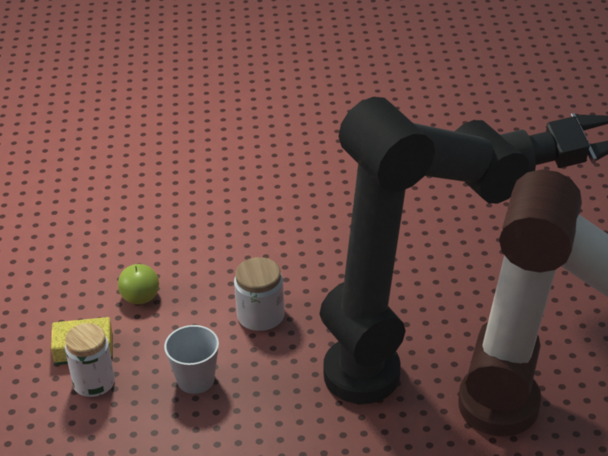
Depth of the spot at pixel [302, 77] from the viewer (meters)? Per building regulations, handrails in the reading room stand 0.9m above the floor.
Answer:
2.7
